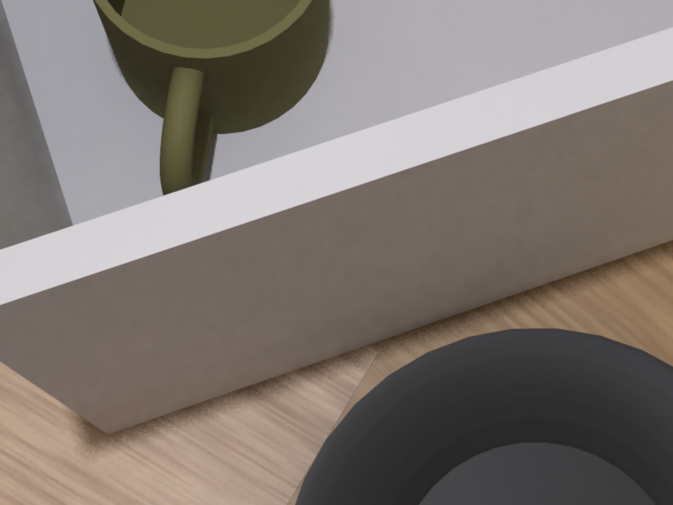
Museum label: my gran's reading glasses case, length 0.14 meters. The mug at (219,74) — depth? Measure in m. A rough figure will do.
0.45

